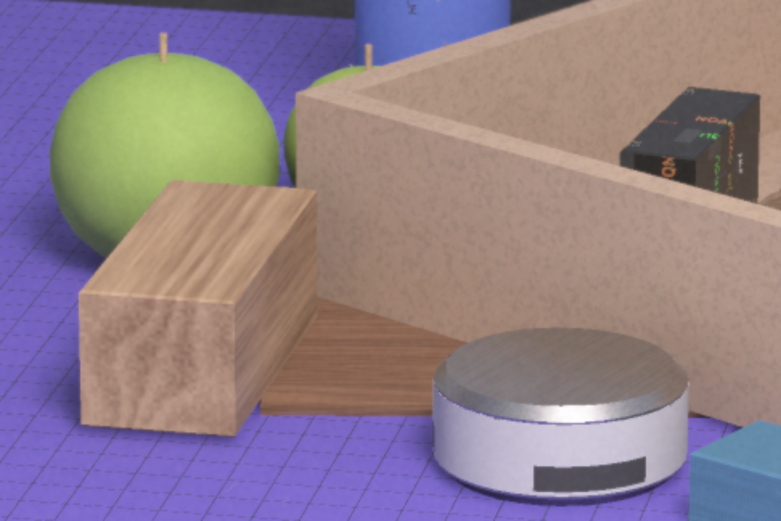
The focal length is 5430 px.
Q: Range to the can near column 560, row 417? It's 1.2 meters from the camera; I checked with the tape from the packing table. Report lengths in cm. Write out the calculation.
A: Depth = 120.0 cm (as stated)
So the depth is 120.0 cm.
